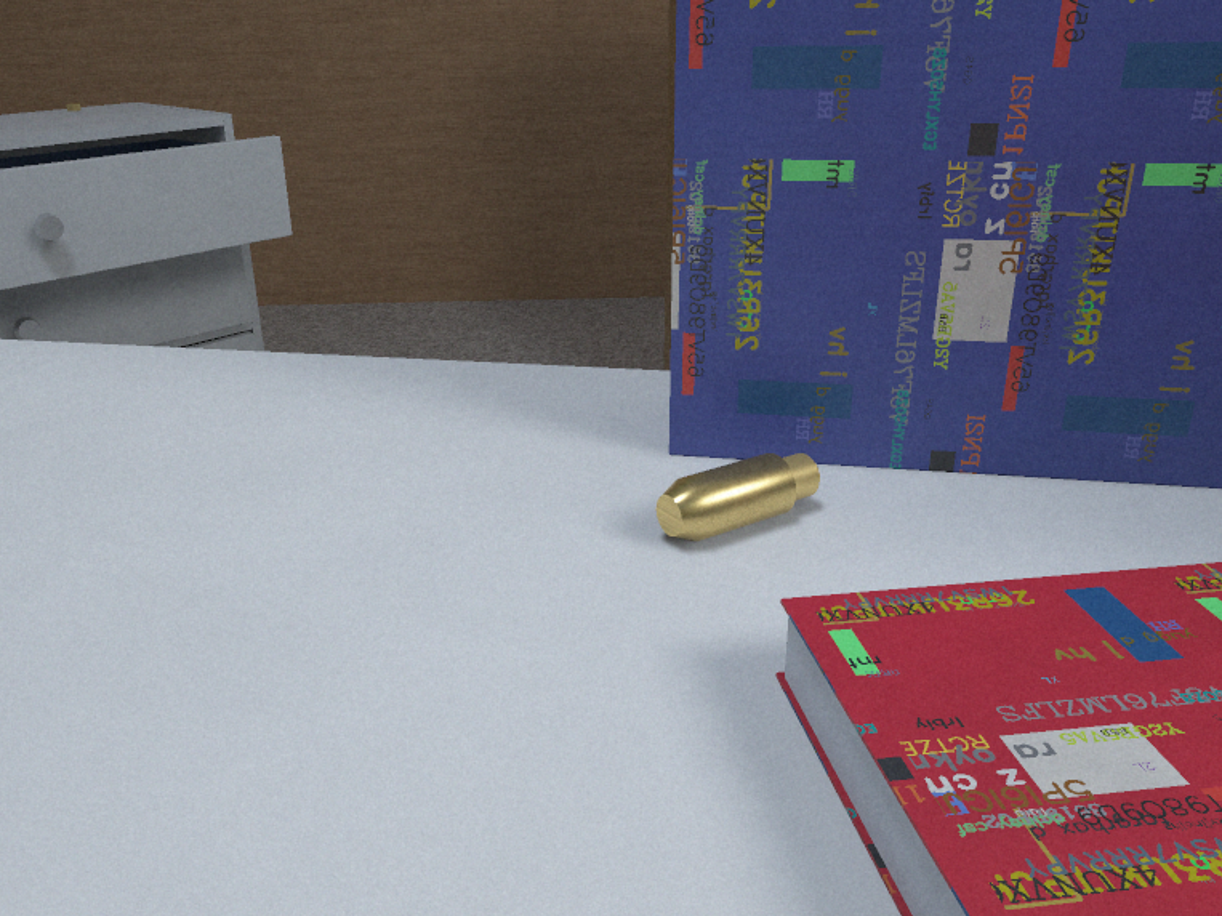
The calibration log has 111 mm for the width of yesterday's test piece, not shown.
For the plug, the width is 18 mm.
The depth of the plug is 330 mm.
